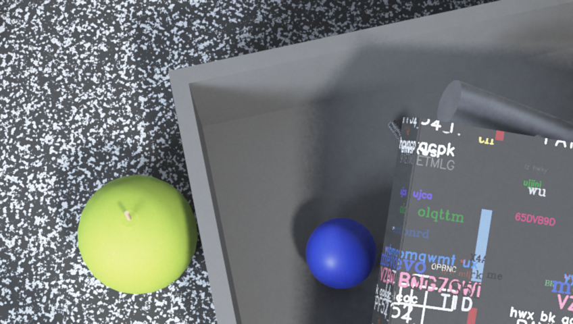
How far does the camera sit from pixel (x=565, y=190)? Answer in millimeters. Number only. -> 846
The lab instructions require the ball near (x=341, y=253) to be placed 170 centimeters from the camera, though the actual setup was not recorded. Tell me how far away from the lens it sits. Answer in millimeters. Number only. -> 930
